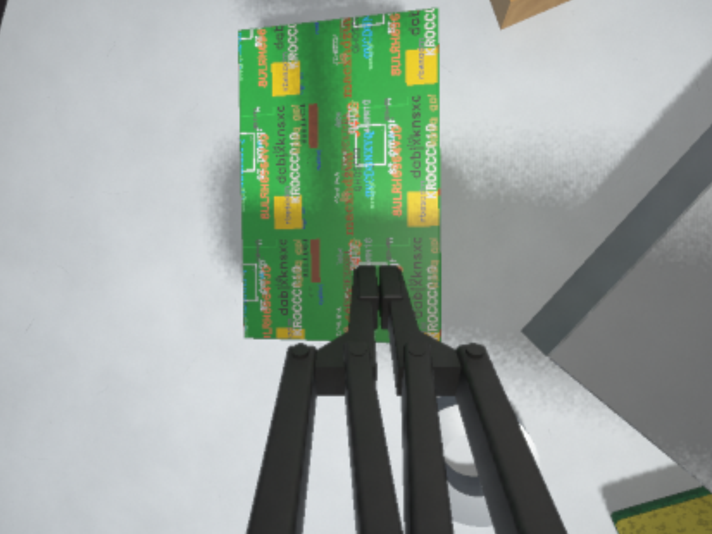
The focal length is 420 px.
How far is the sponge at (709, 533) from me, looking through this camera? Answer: approx. 19.5 cm
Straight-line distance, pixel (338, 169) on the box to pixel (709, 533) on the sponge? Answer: approx. 22.5 cm
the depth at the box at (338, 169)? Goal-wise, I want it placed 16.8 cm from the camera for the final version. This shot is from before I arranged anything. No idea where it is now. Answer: approx. 15.6 cm
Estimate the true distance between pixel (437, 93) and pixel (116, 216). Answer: approx. 21.7 cm
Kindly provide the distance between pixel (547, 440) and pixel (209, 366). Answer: approx. 19.6 cm
